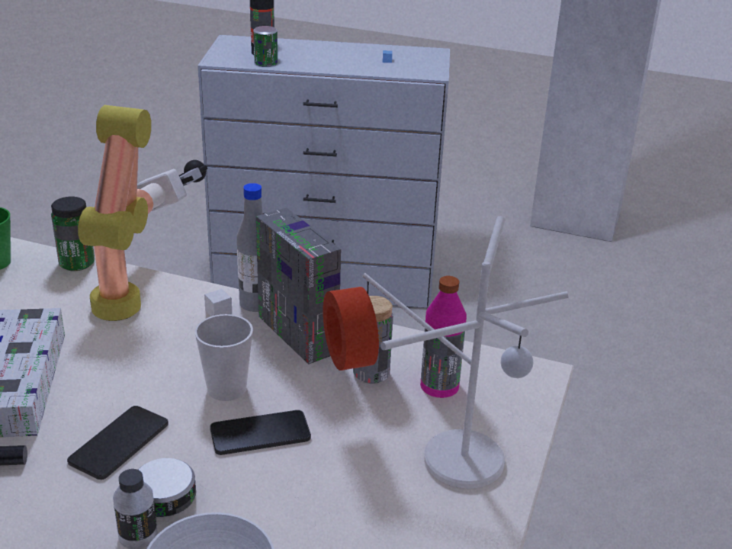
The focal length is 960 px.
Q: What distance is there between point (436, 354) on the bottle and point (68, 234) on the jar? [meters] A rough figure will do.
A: 0.7 m
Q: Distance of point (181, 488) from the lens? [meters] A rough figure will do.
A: 1.3 m
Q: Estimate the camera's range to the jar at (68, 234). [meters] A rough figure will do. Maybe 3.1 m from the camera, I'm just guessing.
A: 1.8 m
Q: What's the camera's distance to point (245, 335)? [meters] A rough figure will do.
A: 1.5 m
